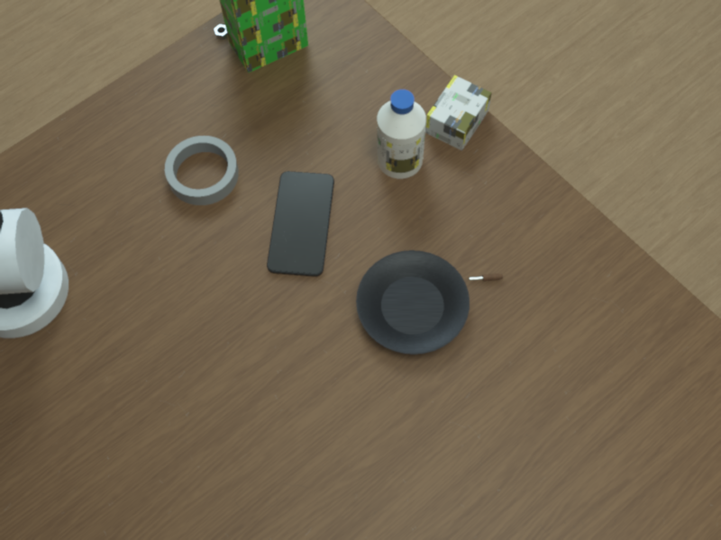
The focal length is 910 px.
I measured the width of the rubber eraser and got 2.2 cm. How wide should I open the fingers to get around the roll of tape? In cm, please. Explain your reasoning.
Depth ≈ 125.4 cm
Opposite edges: (168, 181), (235, 159)
Span in pixels = √((235 − 168)² + (181 − 159)²) = 71 px
Physical span = depth × span in pixels / focal length = 125.4 × 71 / 910 = 9.8 cm
